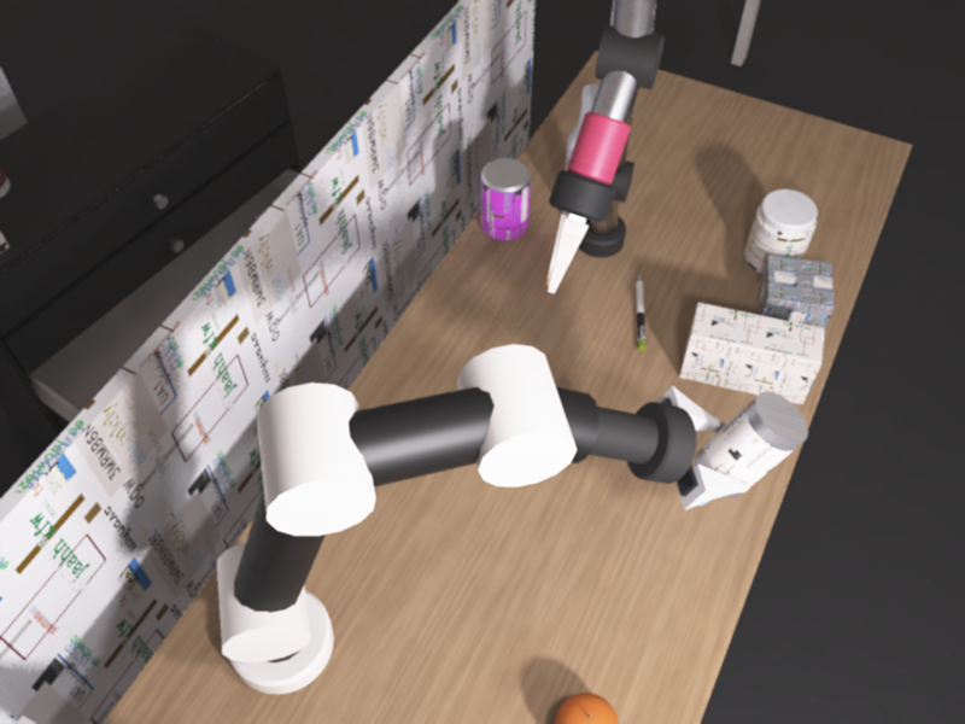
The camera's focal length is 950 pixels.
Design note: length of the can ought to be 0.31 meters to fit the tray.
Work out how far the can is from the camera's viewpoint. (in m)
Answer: About 1.42 meters.
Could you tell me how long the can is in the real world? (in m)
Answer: About 0.12 meters.
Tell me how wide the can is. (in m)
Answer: About 0.07 meters.
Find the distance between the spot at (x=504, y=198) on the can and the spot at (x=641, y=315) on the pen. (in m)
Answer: About 0.27 meters.
